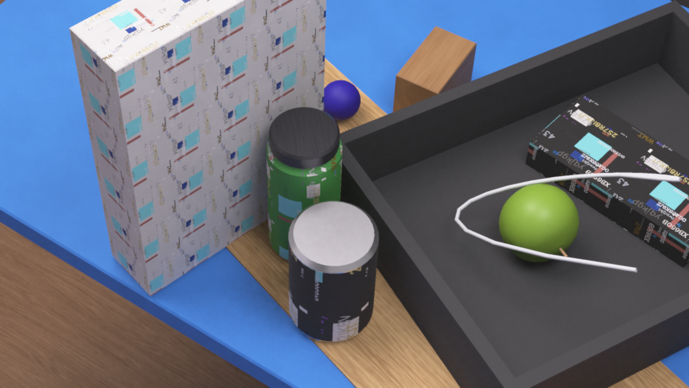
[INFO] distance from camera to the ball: 123.3 centimetres.
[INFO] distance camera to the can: 101.6 centimetres.
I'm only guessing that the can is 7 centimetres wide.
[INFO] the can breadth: 7.2 centimetres.
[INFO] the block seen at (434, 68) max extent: 8.6 centimetres.
